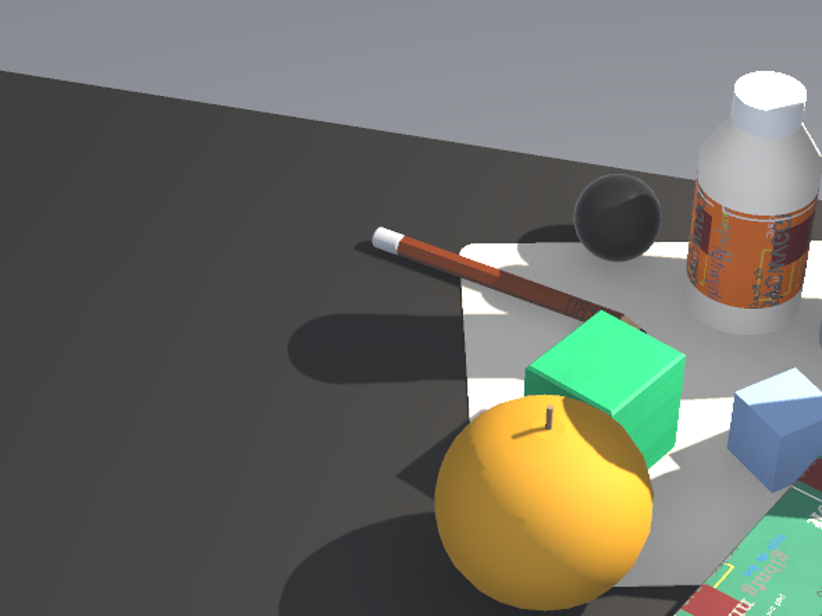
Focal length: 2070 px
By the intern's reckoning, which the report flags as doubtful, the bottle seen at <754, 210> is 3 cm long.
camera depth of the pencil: 92 cm.
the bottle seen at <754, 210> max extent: 12 cm.
